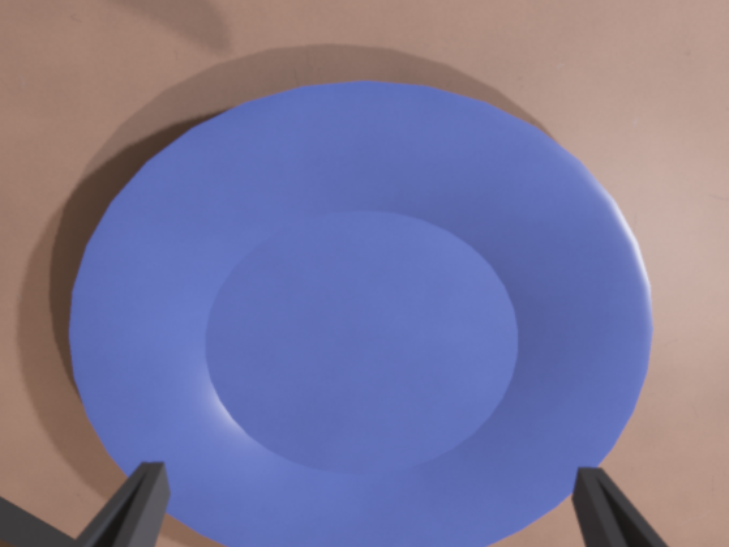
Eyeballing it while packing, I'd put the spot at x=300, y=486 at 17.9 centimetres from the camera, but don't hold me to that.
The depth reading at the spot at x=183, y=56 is 18.2 centimetres.
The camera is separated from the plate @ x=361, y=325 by 21.7 centimetres.
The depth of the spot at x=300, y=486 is 24.4 centimetres.
